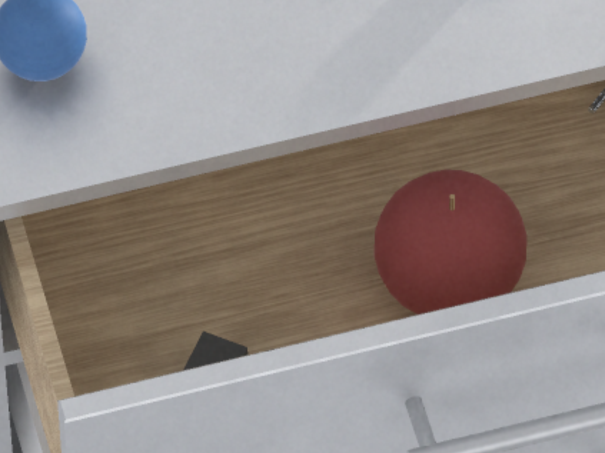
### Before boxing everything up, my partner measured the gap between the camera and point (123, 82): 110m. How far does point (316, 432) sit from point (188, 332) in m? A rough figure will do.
Roughly 0.1m in a straight line.

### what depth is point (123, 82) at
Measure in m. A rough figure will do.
It looks closer to 2.7m, so I'd double-check that 110m.

